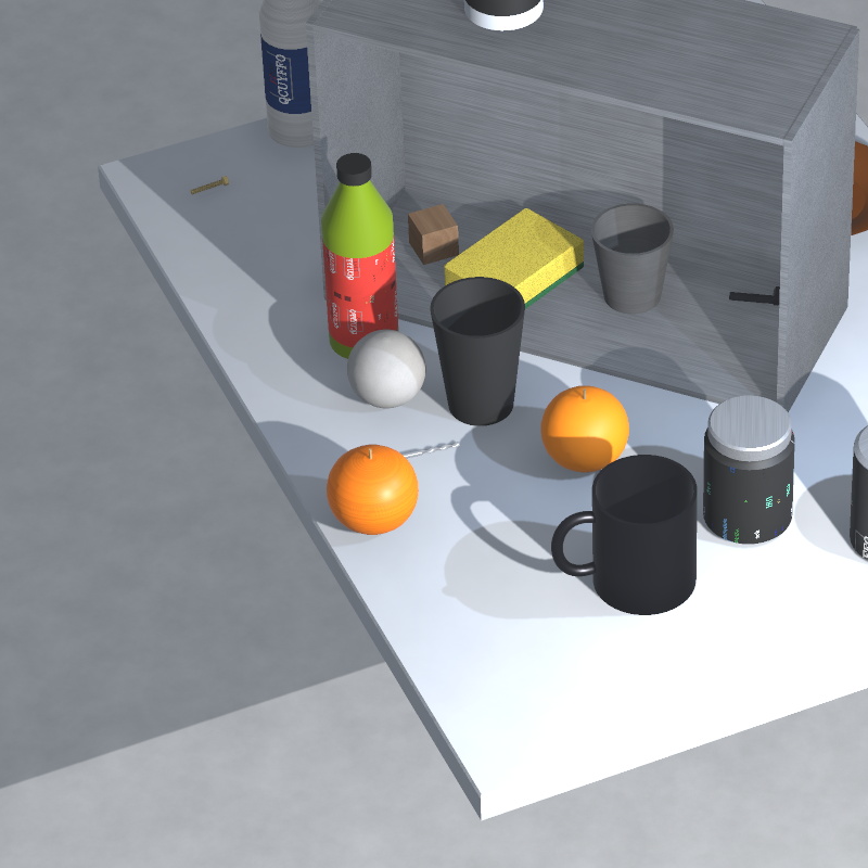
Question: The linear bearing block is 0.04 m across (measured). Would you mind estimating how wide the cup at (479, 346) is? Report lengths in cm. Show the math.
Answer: Distance from the camera ≈ 359.1 cm
Edge pixels: (440, 358), (520, 343)
Apparent size = √((520 - 440)² + (358 - 343)²) = 81 px
Focal length ≈ 4180 px
Actual size = distance from the camera × apparent size / focal length = 359.1 × 81 / 4180 = 7.0 cm
